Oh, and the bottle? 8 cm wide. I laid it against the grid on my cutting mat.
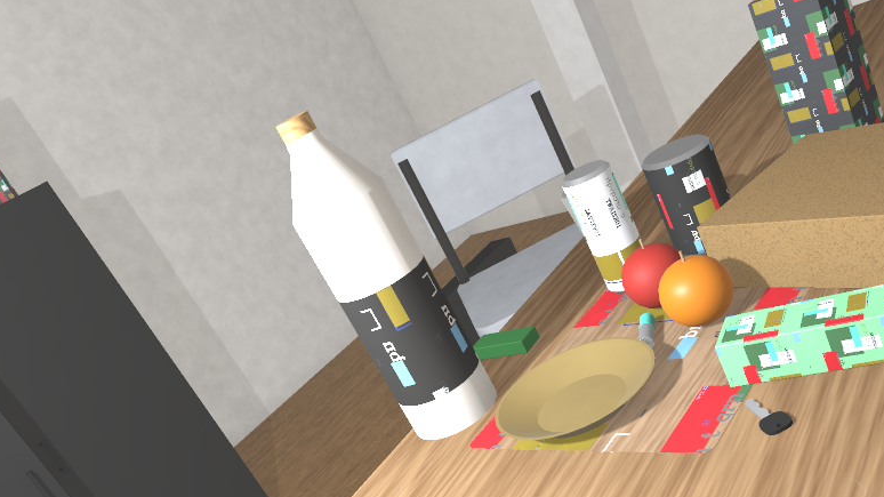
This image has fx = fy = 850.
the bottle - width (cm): 8
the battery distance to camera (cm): 75
